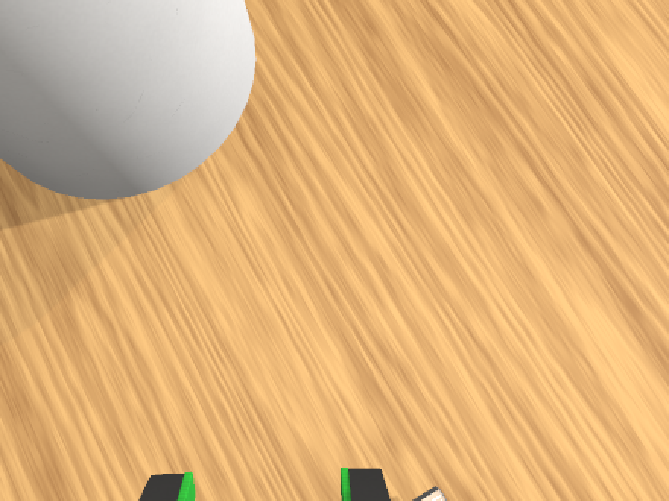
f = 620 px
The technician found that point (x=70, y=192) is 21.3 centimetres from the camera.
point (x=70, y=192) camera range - 21.3 centimetres
